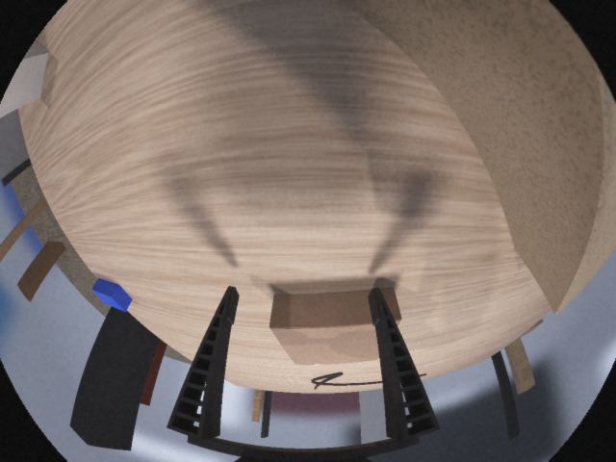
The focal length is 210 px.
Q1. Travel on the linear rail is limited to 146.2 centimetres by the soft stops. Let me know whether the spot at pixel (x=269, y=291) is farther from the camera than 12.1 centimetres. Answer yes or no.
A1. Yes

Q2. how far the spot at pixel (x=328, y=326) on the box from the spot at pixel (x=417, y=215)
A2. 8.9 centimetres

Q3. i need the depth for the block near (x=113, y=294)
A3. 16.1 centimetres

